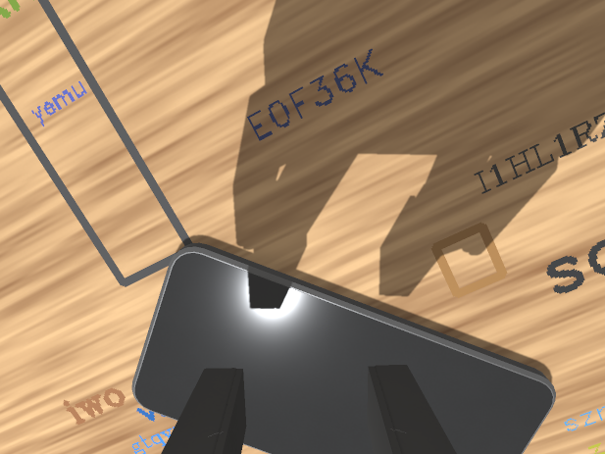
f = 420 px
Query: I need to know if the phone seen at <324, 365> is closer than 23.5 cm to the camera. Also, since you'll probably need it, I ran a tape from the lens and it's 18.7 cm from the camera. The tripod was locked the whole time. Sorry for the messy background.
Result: Yes
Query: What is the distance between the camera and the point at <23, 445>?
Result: 22 cm
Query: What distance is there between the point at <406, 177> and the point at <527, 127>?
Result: 5 cm
